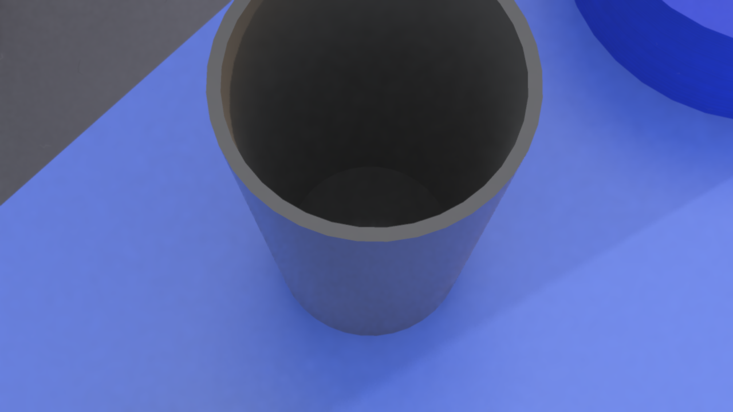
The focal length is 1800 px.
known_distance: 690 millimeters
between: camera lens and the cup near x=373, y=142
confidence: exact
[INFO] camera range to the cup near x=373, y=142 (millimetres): 690
